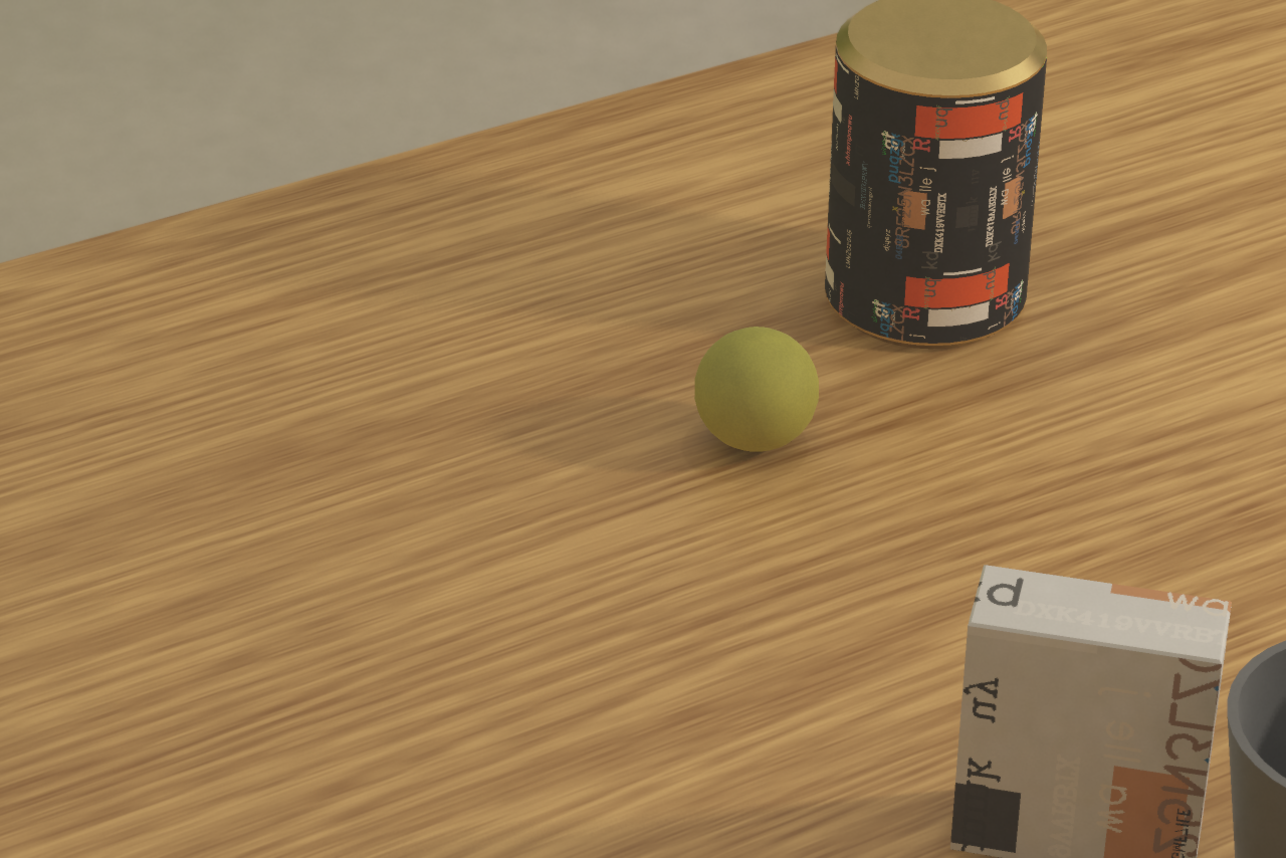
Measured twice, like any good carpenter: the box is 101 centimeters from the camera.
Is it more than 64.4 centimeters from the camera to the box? Yes
